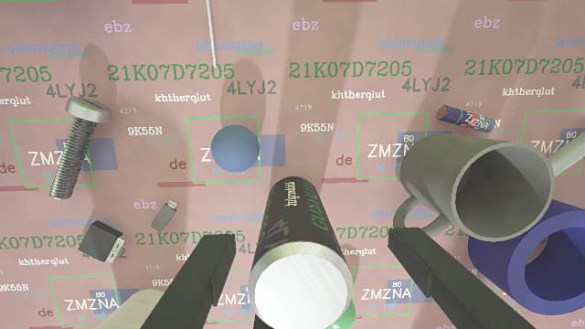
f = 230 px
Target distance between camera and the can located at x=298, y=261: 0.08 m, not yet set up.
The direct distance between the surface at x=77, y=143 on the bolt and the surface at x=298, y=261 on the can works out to 0.23 m.
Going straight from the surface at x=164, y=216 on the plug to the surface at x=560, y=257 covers 0.42 m.
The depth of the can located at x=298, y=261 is 0.11 m.
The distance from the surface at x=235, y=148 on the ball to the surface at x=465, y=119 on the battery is 0.21 m.
